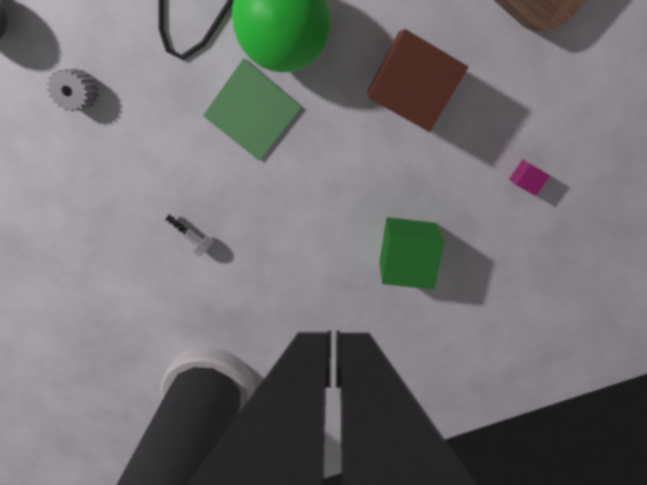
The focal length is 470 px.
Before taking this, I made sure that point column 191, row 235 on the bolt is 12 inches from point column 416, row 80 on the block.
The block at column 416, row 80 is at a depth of 17 inches.
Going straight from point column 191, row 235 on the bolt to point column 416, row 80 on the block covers 12 inches.
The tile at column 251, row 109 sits 20 inches from the camera.
